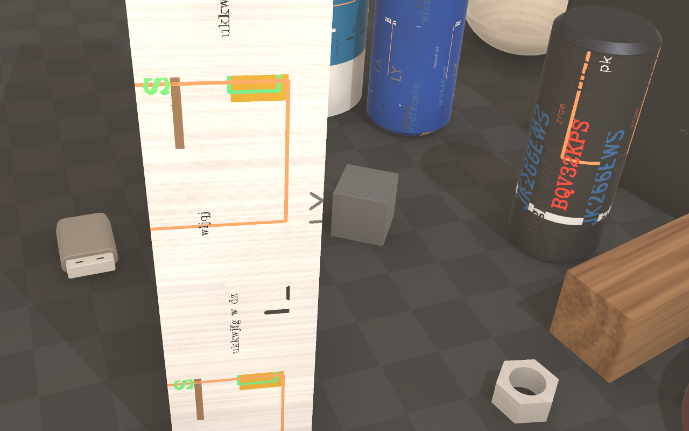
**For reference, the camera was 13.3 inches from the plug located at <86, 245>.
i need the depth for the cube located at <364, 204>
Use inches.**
about 13.9 inches

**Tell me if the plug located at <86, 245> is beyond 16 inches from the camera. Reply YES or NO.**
NO

